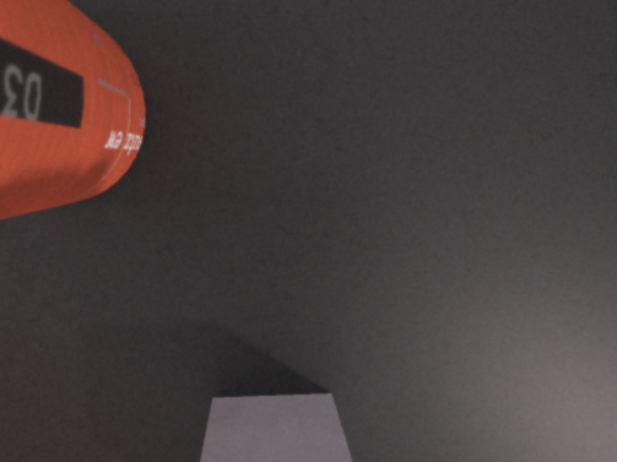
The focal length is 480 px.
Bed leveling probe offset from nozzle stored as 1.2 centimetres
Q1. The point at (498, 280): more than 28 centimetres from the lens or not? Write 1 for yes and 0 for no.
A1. 0

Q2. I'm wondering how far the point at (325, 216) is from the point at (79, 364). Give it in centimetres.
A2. The direct distance between the point at (79, 364) and the point at (325, 216) works out to 11 centimetres.

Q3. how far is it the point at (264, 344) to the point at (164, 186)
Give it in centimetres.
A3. The distance from the point at (264, 344) to the point at (164, 186) is 7 centimetres.

